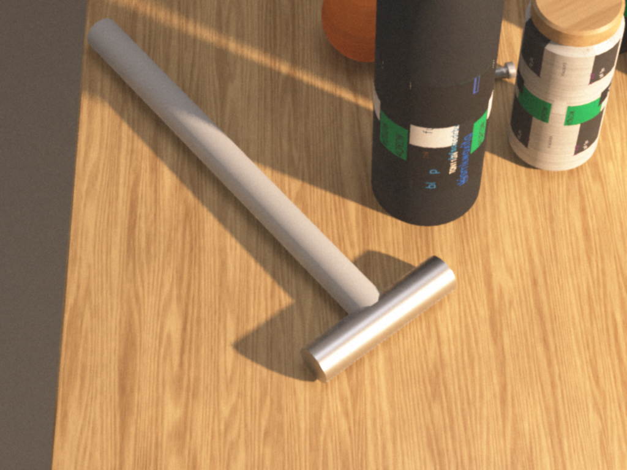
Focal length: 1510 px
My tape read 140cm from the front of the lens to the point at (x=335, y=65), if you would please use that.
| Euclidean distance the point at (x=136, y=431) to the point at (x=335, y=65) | 41cm |
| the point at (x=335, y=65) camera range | 140cm |
